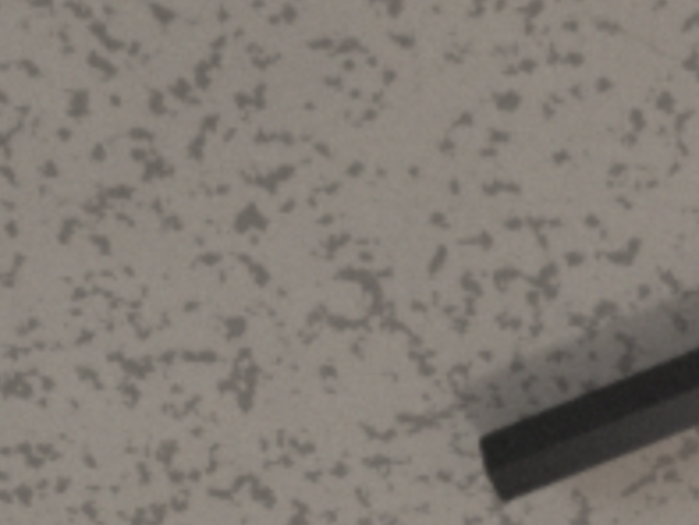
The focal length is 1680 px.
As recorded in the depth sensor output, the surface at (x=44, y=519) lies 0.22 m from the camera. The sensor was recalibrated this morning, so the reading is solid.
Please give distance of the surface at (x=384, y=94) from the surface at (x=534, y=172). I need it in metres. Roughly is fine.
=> 0.02 m
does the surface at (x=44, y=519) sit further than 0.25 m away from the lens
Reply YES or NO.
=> NO
